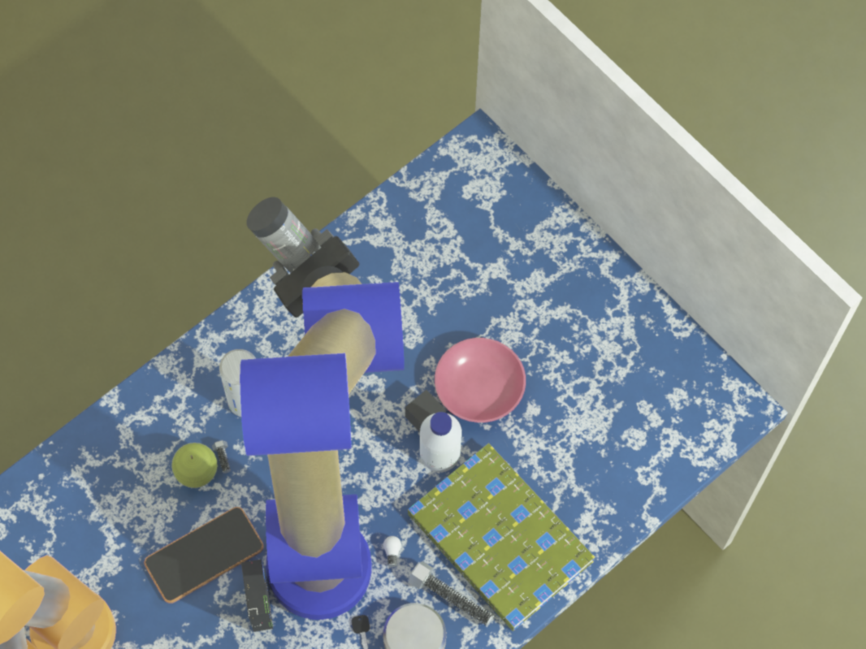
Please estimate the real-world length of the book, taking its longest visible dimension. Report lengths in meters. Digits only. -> 0.22
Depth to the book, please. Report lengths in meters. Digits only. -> 2.56
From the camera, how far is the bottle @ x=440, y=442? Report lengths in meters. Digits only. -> 2.54
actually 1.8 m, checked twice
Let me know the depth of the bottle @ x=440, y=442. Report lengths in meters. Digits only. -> 1.8
